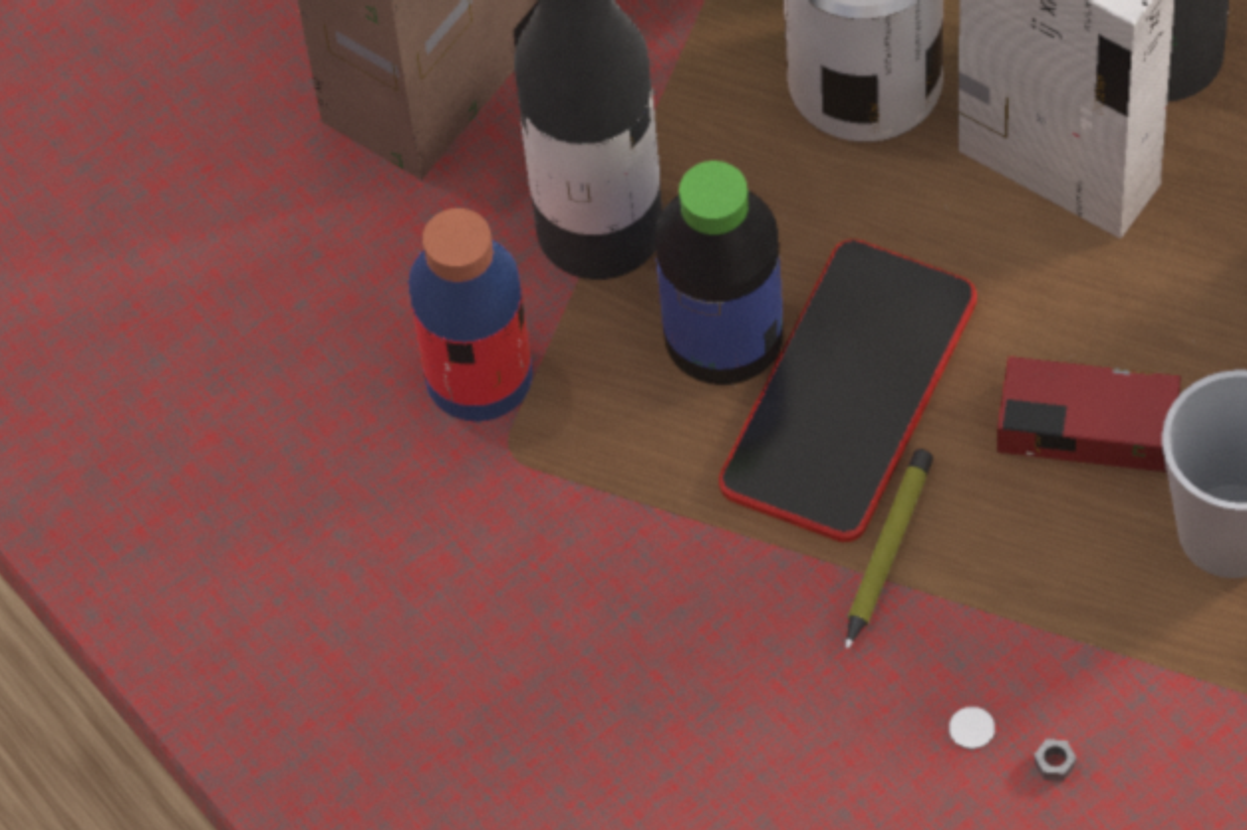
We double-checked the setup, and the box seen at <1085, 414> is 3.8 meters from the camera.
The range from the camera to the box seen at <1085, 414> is 3.8 meters.
